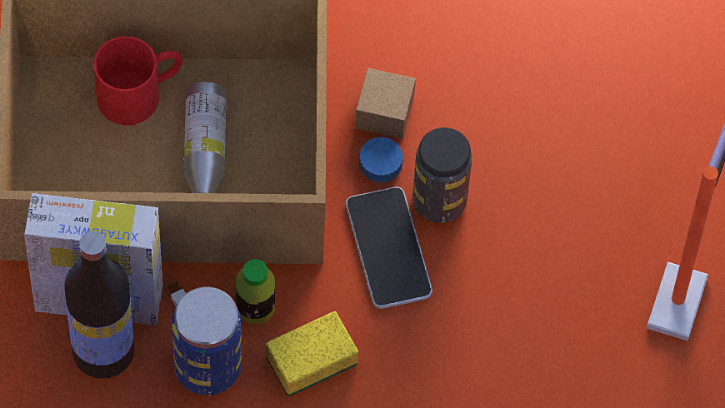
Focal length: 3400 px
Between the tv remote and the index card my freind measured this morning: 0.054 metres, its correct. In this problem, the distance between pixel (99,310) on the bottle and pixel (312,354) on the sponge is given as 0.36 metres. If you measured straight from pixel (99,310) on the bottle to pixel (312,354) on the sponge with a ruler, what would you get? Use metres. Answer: 0.36
